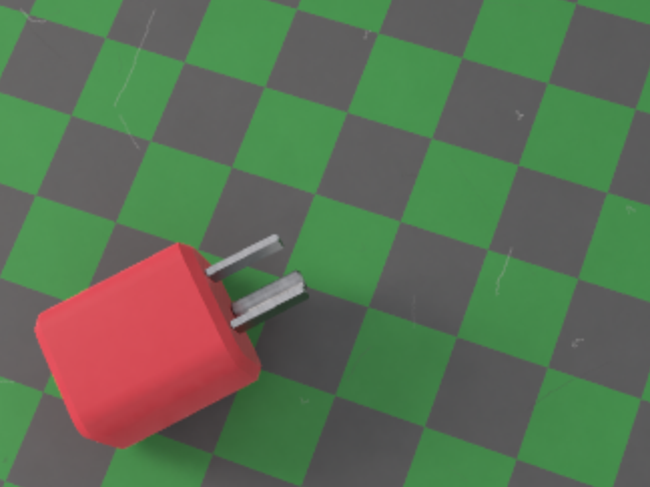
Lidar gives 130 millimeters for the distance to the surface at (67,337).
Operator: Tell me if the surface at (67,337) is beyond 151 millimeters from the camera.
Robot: no
